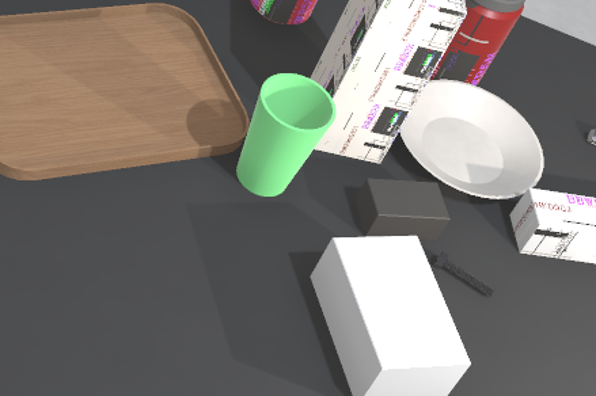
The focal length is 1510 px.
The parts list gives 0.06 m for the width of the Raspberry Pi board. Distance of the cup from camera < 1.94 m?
Yes.

